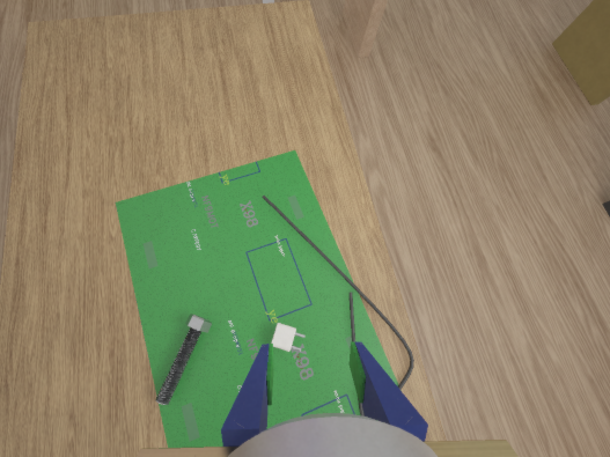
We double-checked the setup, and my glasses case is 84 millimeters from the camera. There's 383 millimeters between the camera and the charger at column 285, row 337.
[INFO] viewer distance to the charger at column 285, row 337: 383 millimeters
